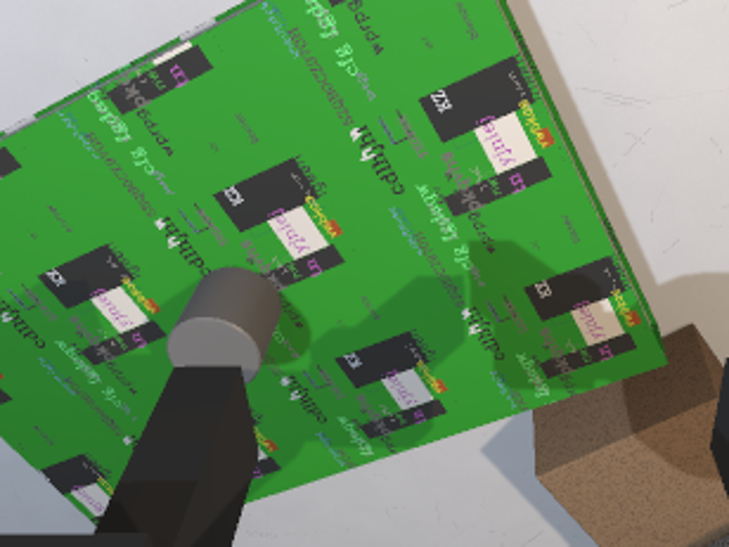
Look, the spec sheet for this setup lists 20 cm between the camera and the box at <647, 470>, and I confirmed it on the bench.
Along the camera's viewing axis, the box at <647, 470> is 20 cm out.
